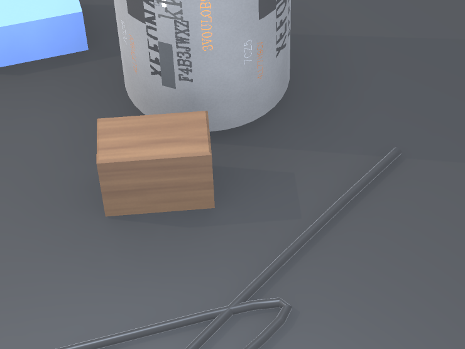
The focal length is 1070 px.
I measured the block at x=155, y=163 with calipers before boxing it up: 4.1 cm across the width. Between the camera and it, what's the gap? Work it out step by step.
True size = 4.1 cm, as given
Edge pixels: (97, 167), (211, 159)
Size in pixels = √((211 - 97)² + (167 - 159)²) = 114 px
Distance = focal length × true size / size in pixels = 1070 × 4.1 / 114 = 38.5 cm
